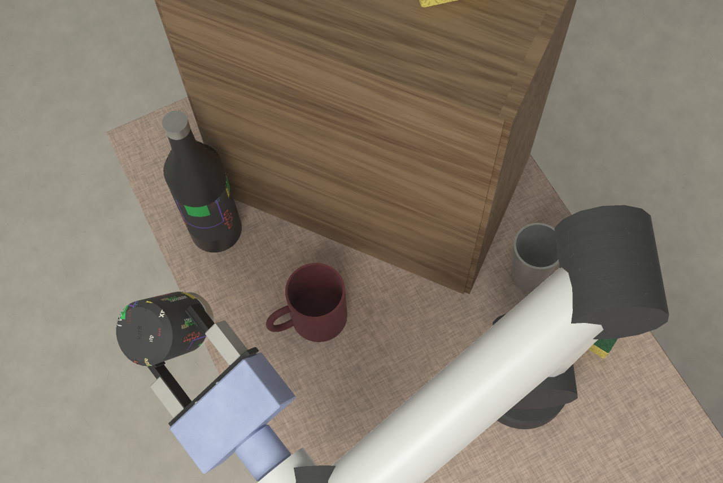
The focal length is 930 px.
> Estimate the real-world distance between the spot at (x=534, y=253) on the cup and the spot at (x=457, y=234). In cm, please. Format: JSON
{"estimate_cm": 19.8}
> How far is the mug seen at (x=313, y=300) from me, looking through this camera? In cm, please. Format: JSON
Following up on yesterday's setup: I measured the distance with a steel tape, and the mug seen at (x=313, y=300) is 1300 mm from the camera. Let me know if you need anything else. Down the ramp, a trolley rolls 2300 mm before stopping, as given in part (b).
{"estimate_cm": 130}
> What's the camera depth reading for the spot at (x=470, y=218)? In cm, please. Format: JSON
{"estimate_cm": 109}
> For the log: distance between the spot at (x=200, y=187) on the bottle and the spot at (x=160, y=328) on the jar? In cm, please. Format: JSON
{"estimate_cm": 27.9}
